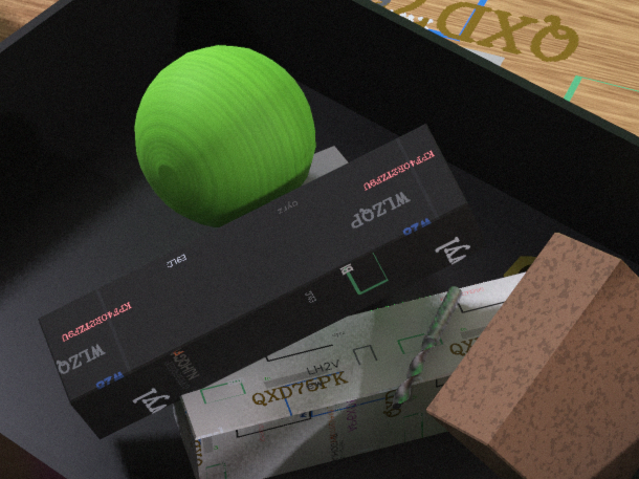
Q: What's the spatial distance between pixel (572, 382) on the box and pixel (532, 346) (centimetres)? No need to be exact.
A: The segment joining pixel (572, 382) on the box and pixel (532, 346) has a length of 2 cm.
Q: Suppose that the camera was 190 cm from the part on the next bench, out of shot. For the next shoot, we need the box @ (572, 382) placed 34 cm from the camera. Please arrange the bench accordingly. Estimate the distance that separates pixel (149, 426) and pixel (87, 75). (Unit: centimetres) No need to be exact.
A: A straight line from pixel (149, 426) to pixel (87, 75) would be 21 cm long.
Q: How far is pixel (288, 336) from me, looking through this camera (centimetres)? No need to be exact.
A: The camera sees pixel (288, 336) at a depth of 106 cm.
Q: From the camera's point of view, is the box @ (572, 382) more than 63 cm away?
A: Yes.
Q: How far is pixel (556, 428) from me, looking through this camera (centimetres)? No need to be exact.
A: Along the camera's viewing axis, pixel (556, 428) is 101 cm out.
